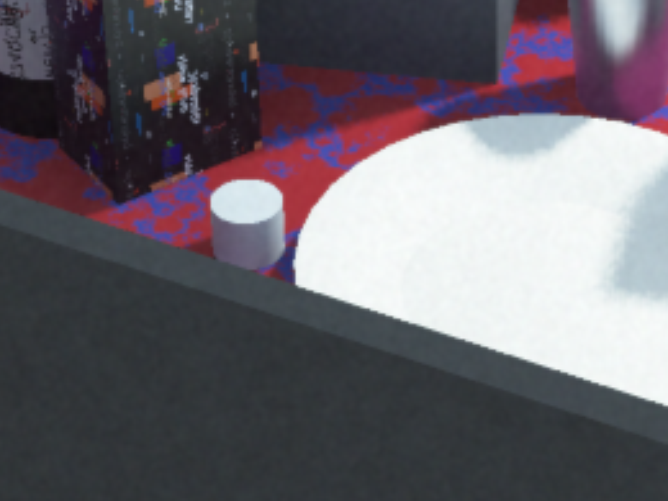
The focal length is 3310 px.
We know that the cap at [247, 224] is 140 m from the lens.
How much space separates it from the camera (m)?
That 140 m doesn't fit this picture. I'd estimate 1.72 m.
